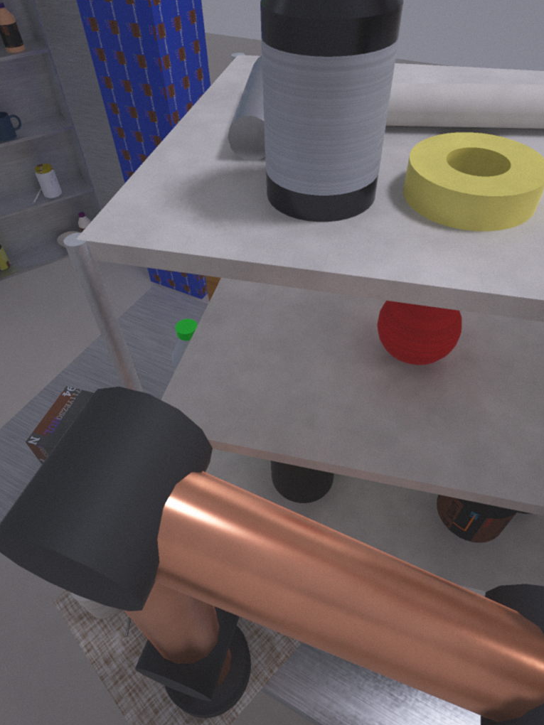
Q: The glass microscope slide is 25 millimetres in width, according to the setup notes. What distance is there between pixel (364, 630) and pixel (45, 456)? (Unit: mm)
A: 500 millimetres
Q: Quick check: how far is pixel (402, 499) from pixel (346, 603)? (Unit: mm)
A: 294 millimetres
